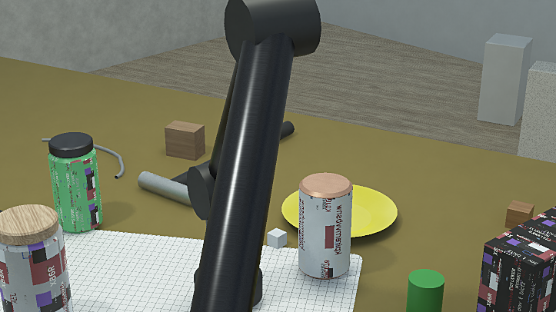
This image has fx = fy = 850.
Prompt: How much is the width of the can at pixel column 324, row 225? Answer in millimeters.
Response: Around 64 millimetres across.

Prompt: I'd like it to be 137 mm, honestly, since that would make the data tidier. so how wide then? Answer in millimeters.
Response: 64 millimetres, roughly.

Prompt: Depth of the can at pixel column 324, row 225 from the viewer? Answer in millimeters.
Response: Close to 1032 millimetres.

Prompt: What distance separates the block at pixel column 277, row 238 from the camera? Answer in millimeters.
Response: The block at pixel column 277, row 238 sits about 1132 millimetres away.

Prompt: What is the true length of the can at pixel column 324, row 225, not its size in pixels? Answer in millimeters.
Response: It comes to about 133 millimetres.

